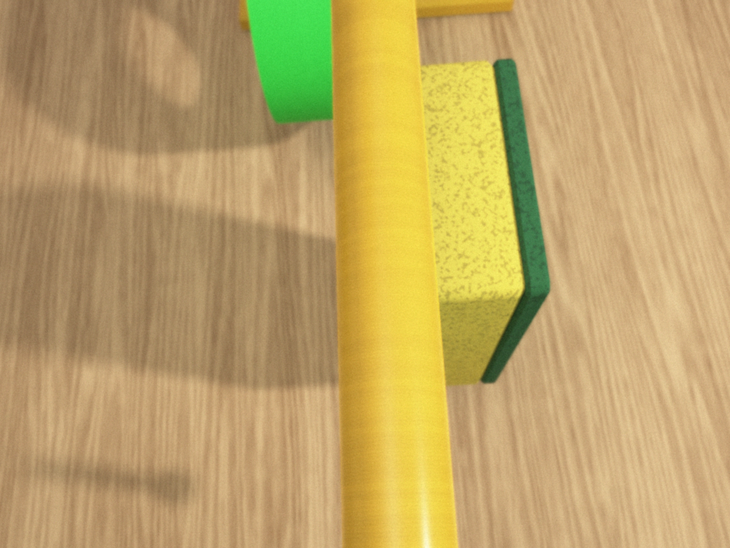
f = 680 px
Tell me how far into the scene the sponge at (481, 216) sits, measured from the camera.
6.8 inches.

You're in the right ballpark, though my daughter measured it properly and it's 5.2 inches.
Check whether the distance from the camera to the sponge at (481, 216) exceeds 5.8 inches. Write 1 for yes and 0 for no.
0

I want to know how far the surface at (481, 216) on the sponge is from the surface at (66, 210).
8.3 inches

